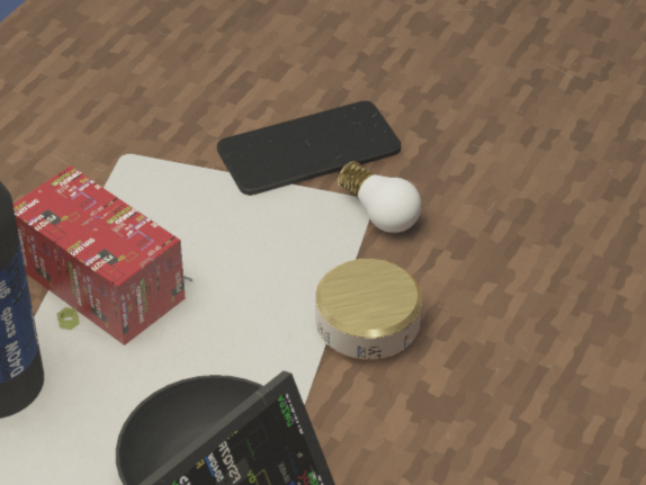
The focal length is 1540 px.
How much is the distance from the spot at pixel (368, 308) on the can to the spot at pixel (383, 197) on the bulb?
4.8 in
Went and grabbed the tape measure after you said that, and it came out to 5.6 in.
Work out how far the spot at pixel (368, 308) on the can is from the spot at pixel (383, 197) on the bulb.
5.6 in
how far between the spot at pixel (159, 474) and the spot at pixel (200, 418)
12.5 in
